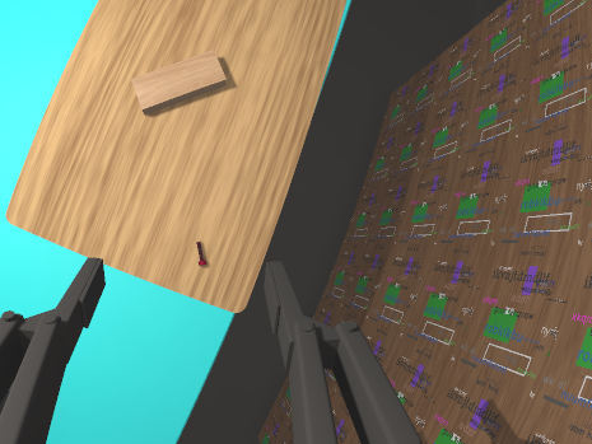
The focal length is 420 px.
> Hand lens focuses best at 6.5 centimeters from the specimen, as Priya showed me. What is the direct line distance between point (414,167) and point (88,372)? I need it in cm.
86.2 centimeters
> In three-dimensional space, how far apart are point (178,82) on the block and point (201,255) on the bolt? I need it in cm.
19.7 centimeters
